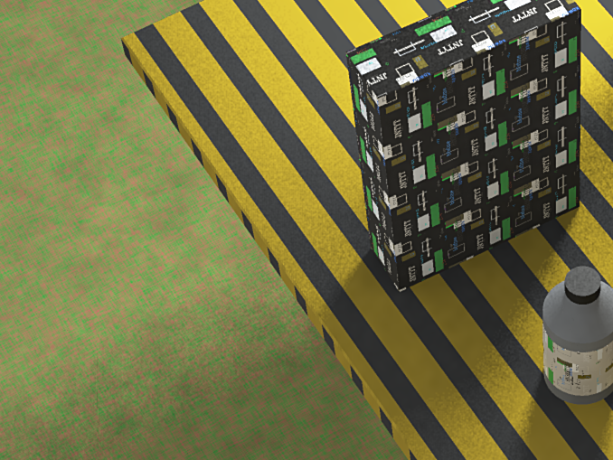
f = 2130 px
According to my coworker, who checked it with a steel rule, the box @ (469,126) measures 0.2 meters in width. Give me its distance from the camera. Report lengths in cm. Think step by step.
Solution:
True span = 20.0 cm (from the question)
Edges: (362, 176), (579, 82)
Span in the image = √((579 − 362)² + (176 − 82)²) = 236 px
Distance = focal length × true span / span in the image = 2130 × 20.0 / 236 = 180.5 cm
